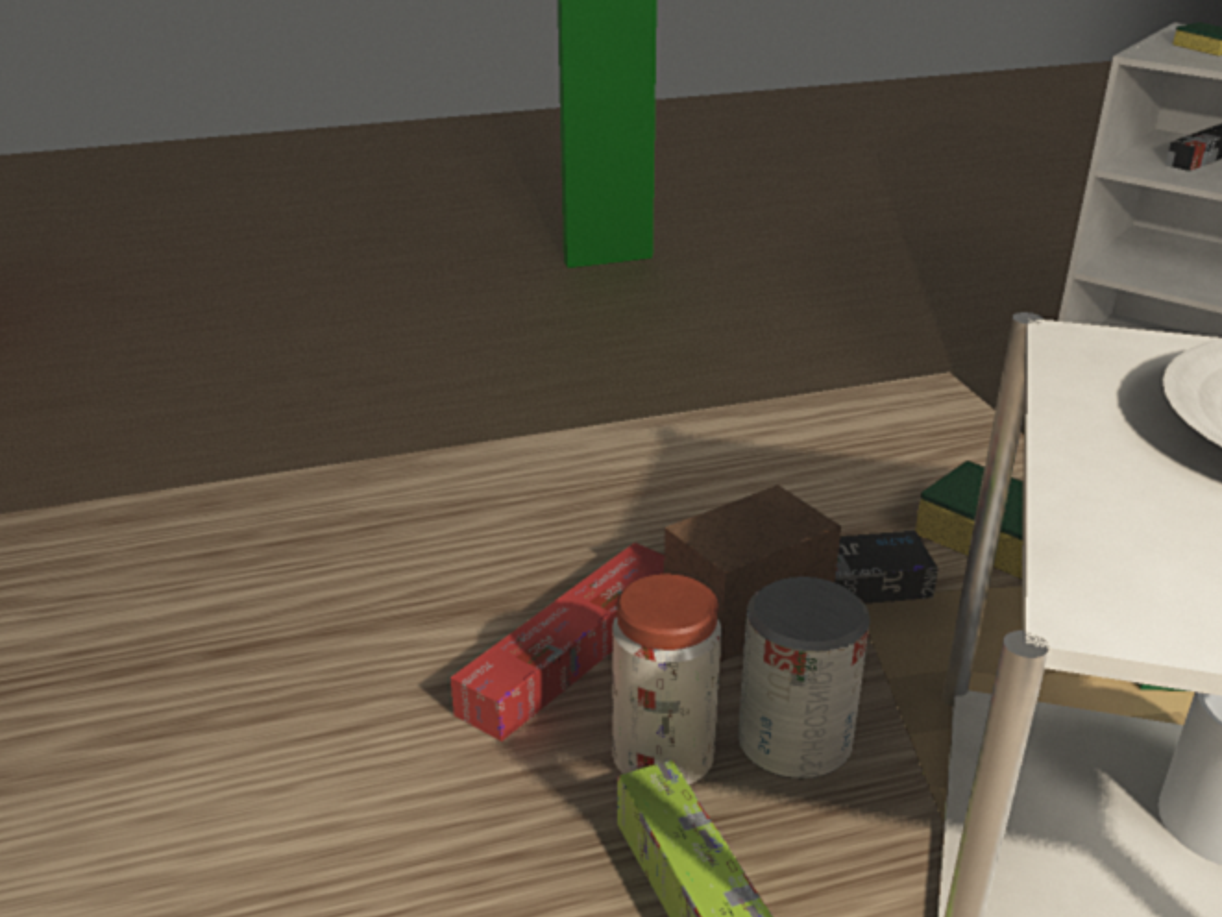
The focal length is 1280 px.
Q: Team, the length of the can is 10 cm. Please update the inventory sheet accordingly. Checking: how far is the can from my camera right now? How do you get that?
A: Real size = 10.0 cm (given)
Edges: (792, 777), (812, 577)
Apparent size = √((812 − 792)² + (777 − 577)²) = 201 px
Depth = focal length × real size ÷ apparent size = 1280 × 10.0 ÷ 201 = 63.7 cm
